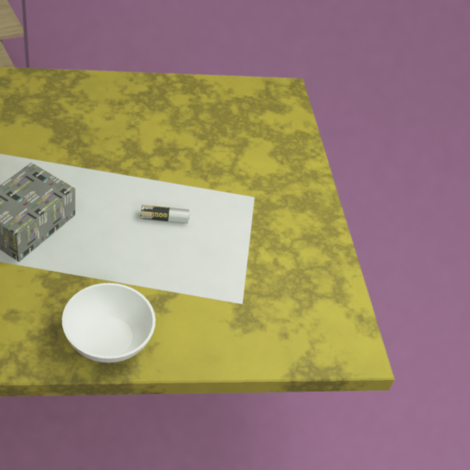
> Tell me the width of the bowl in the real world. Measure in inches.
4.2
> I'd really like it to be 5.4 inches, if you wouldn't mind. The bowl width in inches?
4.2
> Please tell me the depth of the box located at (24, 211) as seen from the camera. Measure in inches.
40
